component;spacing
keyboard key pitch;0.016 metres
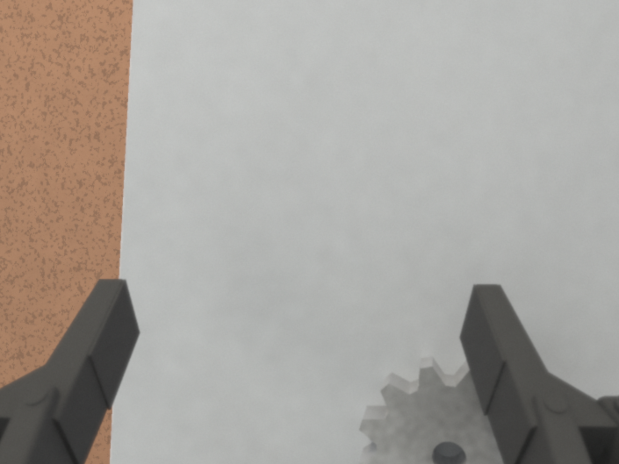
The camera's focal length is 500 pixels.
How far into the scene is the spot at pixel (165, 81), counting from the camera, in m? 0.19
